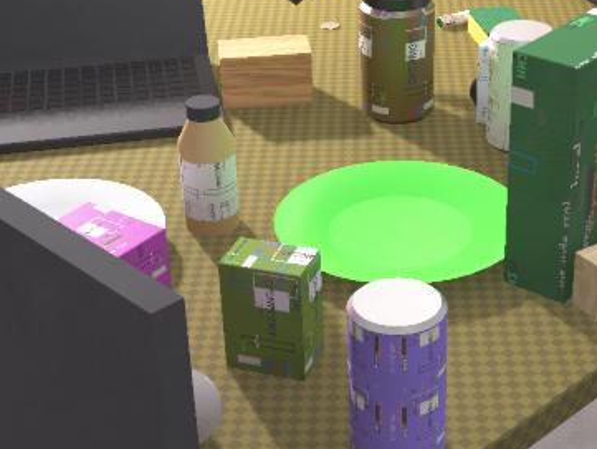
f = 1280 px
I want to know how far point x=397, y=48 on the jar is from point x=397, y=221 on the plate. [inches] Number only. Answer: 9
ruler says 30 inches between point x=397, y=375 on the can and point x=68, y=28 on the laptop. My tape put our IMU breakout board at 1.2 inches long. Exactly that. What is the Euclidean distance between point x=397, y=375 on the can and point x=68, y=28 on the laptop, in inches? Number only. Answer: 30
